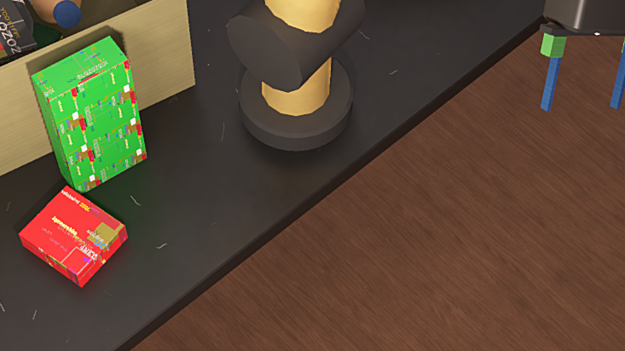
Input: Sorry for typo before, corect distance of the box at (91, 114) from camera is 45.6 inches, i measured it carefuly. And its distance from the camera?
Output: Depth: 45.6 inches.
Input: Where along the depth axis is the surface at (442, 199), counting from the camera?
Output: The depth is 79.6 inches.
